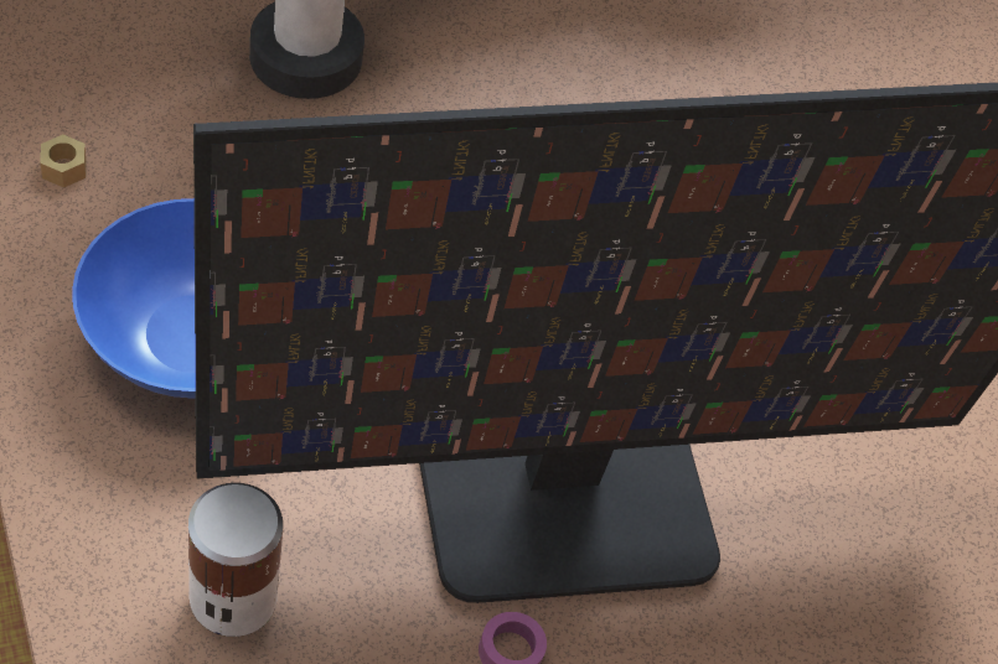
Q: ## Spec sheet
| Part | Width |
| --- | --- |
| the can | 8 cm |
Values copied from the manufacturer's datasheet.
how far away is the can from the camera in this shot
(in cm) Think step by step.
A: Real span ~ 8.0 cm, as given
Endpoints: (189, 559), (279, 559)
Span in pixels = 279 - 189 = 90 px
Focal length ~ 1580 px
Distance = focal length * real span / span in pixels = 1580 * 8.0 / 90 = 140.4 cm
